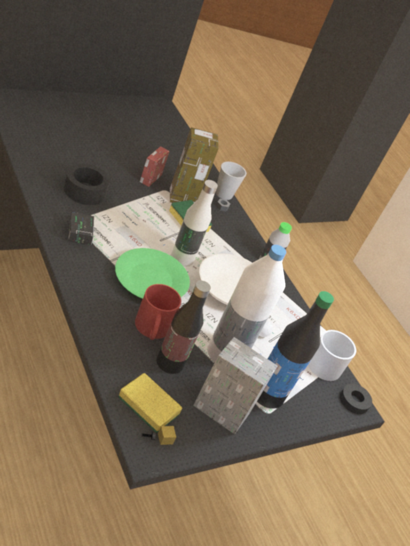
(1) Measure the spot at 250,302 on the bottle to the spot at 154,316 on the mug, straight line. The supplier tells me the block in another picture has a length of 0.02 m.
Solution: 0.22 m
